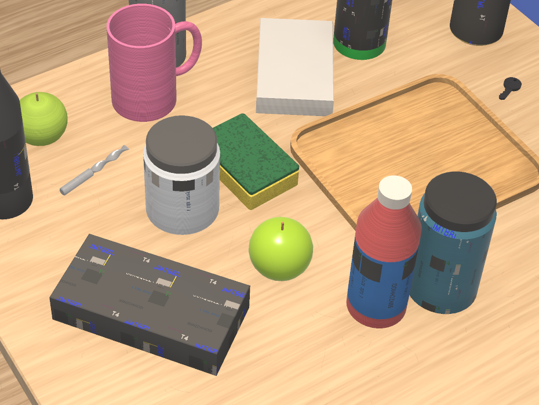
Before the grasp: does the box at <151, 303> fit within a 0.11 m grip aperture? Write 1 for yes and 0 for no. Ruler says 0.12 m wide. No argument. 0
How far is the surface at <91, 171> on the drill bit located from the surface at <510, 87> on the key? I get 0.65 m.
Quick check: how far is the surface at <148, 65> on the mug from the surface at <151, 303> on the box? I get 0.38 m.
